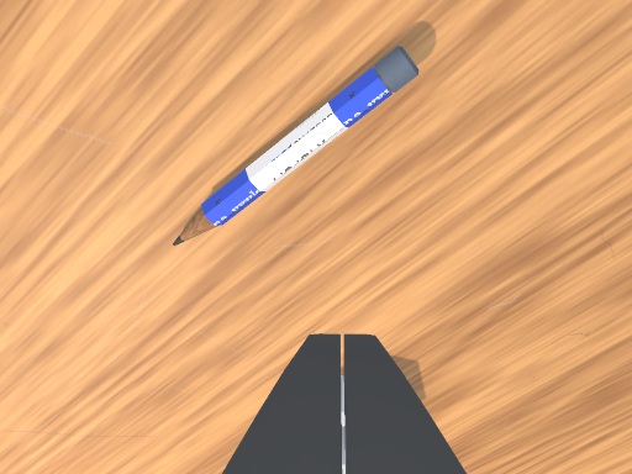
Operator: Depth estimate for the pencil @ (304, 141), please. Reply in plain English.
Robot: Maybe 16.9 centimetres.
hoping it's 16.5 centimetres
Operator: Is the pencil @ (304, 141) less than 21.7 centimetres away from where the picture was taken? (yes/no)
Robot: yes
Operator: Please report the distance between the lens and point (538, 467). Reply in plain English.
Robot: I'd estimate 26.3 centimetres.
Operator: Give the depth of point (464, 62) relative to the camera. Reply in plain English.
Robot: Somewhere near 16.6 centimetres.
